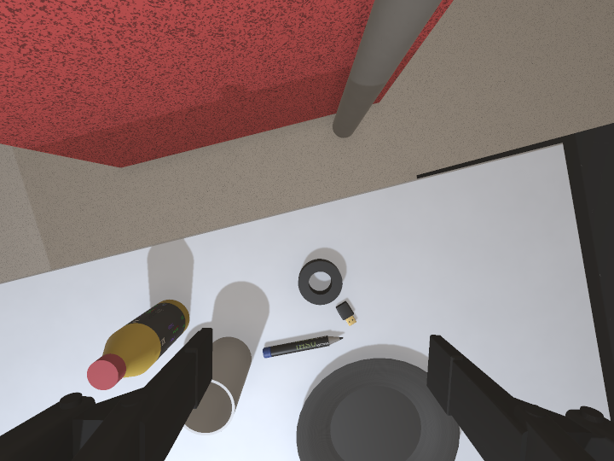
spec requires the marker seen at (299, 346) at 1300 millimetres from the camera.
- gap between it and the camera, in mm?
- 429 millimetres.
